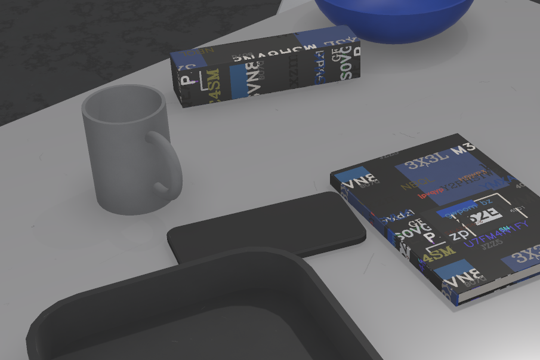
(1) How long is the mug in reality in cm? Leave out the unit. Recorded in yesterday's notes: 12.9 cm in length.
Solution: 12.9
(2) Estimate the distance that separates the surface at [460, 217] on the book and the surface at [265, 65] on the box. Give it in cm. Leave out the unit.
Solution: 33.8
